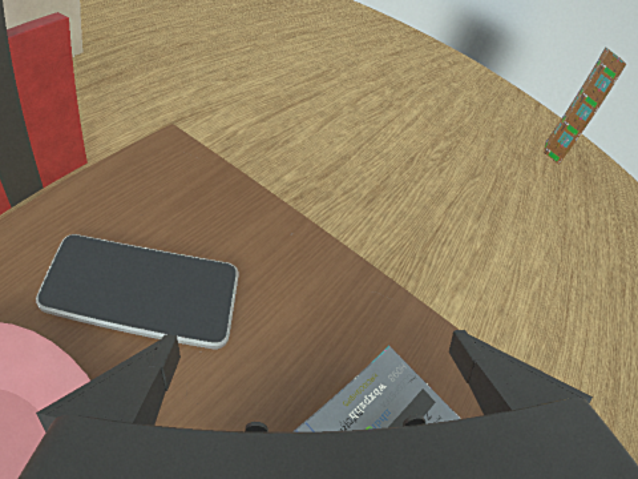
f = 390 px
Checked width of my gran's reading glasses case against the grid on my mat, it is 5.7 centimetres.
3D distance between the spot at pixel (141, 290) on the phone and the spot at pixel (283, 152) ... 160.2 centimetres
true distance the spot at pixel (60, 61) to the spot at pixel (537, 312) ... 219 centimetres
